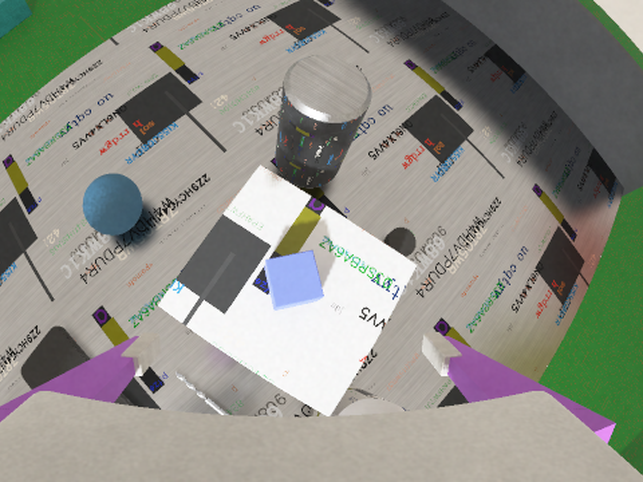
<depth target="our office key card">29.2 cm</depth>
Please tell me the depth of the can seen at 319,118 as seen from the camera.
about 23.9 cm
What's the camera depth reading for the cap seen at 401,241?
about 33.8 cm
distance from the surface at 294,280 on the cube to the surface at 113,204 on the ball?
about 17.1 cm
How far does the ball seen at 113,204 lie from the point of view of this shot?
about 26.2 cm
